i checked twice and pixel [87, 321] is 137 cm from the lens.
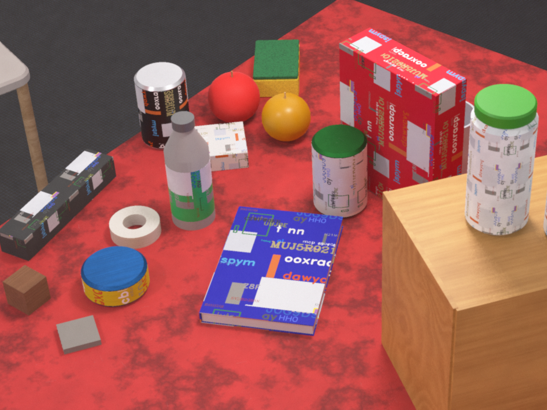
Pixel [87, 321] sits 137 cm from the camera.
